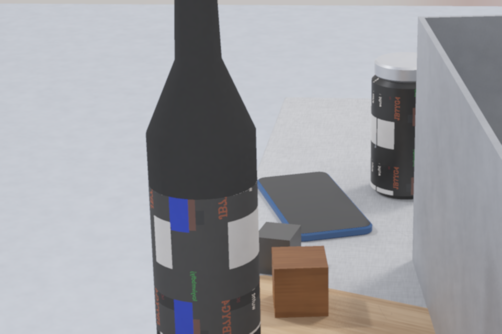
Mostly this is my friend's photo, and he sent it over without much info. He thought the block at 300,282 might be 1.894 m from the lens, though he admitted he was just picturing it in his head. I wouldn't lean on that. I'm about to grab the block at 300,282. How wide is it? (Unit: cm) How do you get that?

Distance from the camera ≈ 96.6 cm
Opposite edges: (272, 282), (328, 281)
Size in pixels = √((328 − 272)² + (282 − 281)²) = 56 px
Focal length ≈ 1220 px
Actual size = distance from the camera × size in pixels / focal length = 96.6 × 56 / 1220 = 4.4 cm
